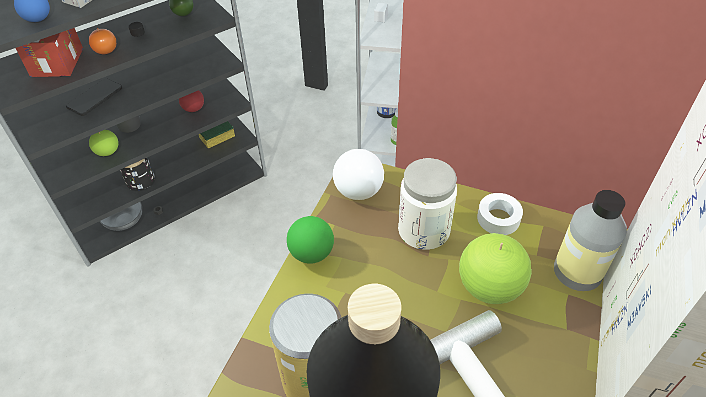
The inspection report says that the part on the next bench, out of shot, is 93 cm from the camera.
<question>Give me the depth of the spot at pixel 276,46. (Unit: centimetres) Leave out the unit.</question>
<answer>259.1</answer>
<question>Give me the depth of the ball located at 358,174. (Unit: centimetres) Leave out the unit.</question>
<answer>75.3</answer>
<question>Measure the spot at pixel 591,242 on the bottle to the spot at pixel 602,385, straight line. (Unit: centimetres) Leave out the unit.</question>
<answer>14.5</answer>
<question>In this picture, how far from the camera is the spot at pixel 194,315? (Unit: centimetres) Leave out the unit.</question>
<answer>173.5</answer>
